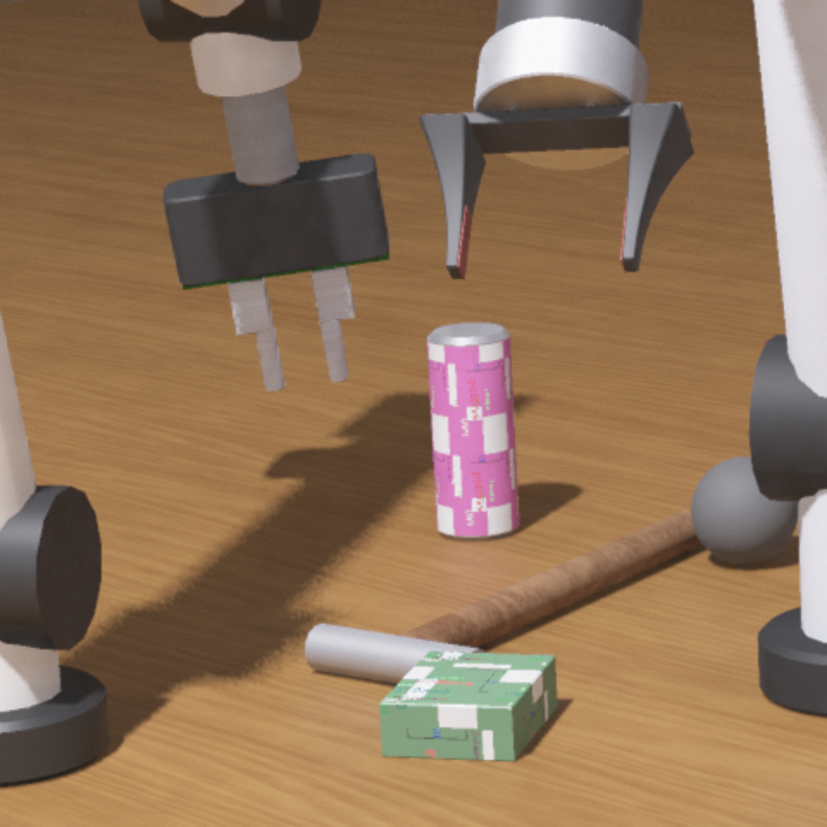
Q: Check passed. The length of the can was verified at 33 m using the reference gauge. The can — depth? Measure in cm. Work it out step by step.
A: 33 m can't be right, so I'll go by the picture.
Real size ≈ 13.9 cm
Edges: (467, 322), (478, 539)
Size in pixels = √((478 - 467)² + (539 - 322)²) = 217 px
Focal length ≈ 3520 px
Depth = focal length × real size / size in pixels = 3520 × 13.9 / 217 = 225.5 cm
